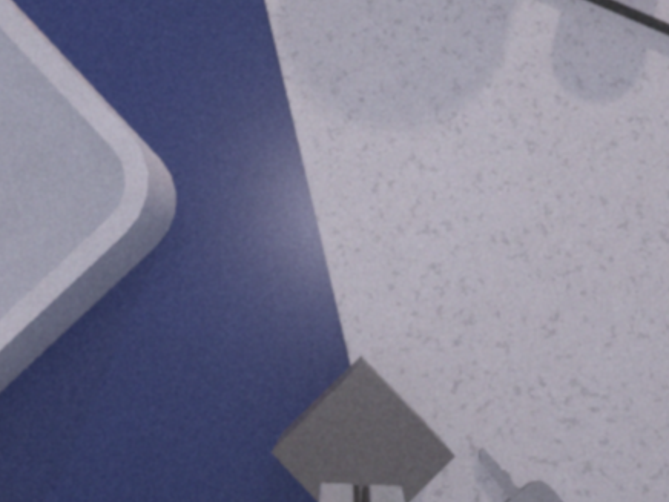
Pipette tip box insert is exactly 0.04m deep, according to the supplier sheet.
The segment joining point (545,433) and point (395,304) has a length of 0.07m.
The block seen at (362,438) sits 0.24m from the camera.
